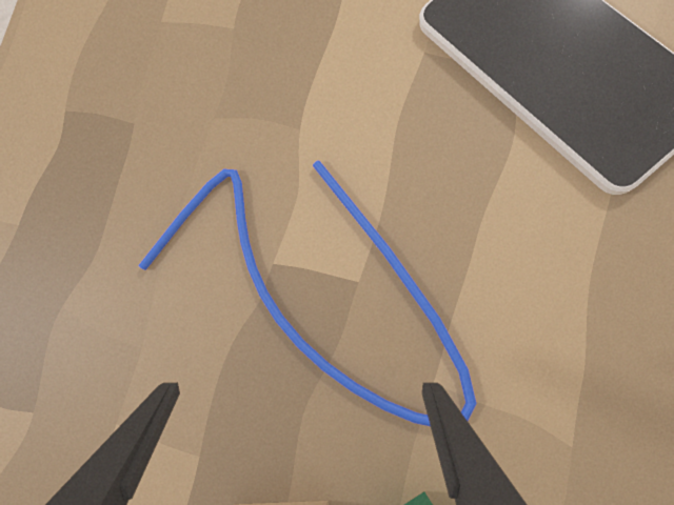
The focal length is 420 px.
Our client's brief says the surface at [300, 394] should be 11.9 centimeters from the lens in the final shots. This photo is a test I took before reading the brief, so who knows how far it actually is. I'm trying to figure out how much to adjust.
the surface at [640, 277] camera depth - 20.1 centimeters
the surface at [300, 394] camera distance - 22.2 centimeters
